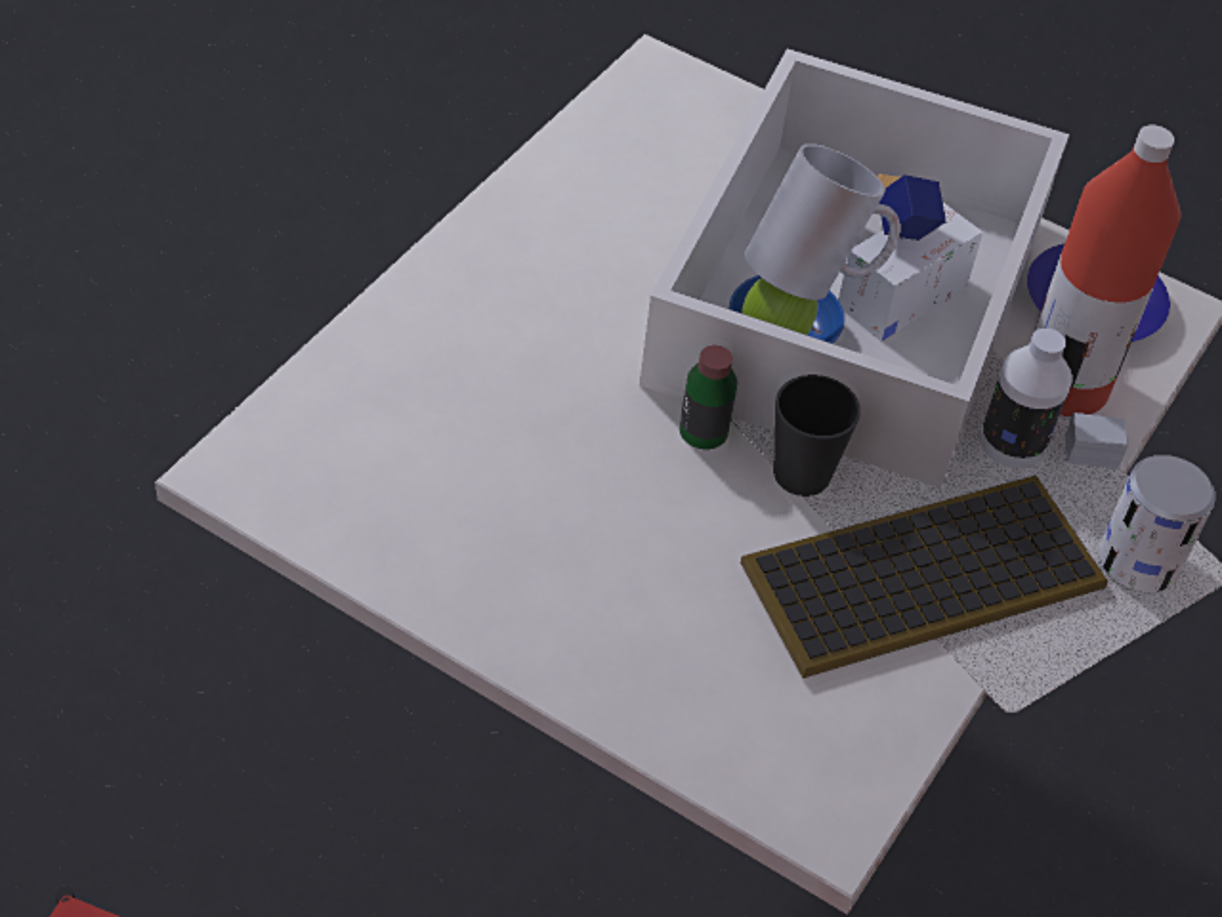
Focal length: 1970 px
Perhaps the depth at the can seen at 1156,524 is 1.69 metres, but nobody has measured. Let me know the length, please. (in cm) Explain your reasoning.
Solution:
Depth ≈ 172.6 cm
Edge pixels: (1125, 586), (1185, 460)
Size in the image = √((1185 − 1125)² + (586 − 460)²) = 140 px
Real size = depth × size in the image / focal length = 172.6 × 140 / 1970 = 12.3 cm
